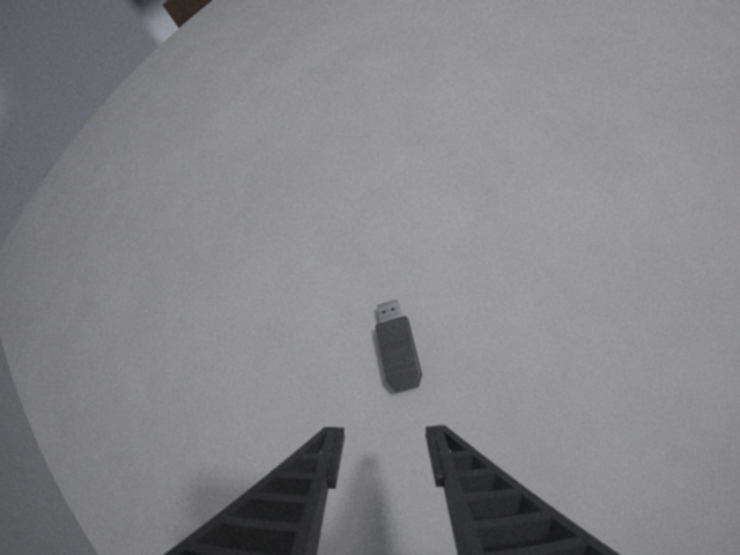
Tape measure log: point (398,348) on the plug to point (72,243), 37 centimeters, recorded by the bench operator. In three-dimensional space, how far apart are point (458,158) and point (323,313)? 11 centimeters
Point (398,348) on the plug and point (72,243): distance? 37 centimeters
